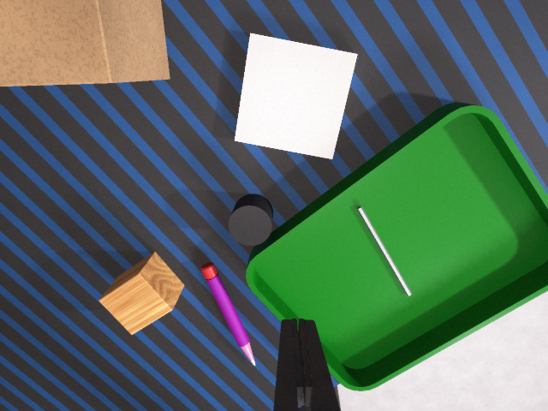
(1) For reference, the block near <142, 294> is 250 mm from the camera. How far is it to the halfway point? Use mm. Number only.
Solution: 125
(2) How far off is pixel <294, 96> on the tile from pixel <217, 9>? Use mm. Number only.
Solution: 67
